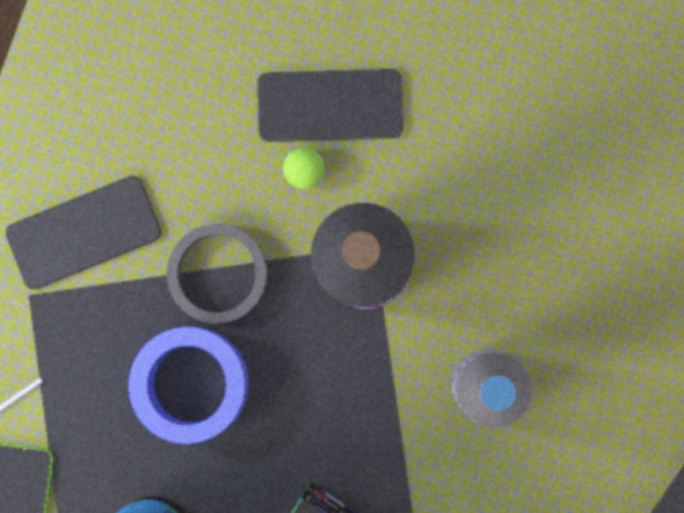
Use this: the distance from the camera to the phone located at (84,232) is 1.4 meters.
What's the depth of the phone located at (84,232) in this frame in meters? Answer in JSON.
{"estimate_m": 1.4}

